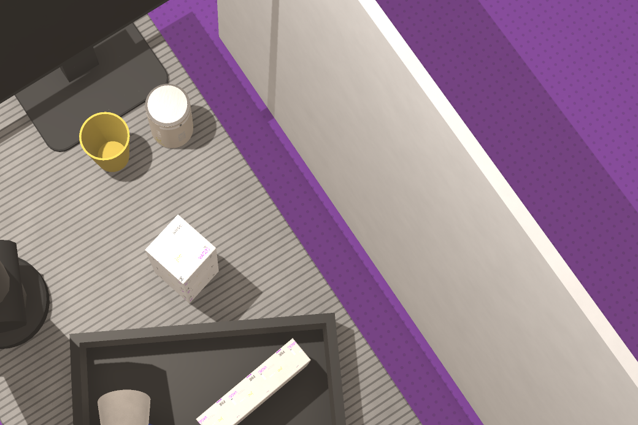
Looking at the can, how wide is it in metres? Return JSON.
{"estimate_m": 0.06}
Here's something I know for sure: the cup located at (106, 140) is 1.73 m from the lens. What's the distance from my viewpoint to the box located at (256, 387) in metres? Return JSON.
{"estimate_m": 1.55}
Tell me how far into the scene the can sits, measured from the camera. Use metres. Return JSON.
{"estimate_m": 1.62}
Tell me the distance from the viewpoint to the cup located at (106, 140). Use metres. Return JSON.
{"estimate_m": 1.73}
